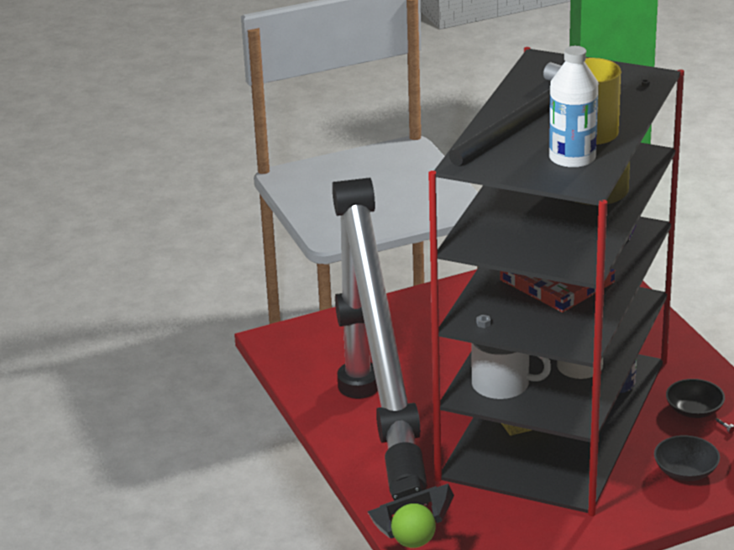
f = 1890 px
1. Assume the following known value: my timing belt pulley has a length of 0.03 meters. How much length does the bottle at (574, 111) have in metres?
0.18 meters.
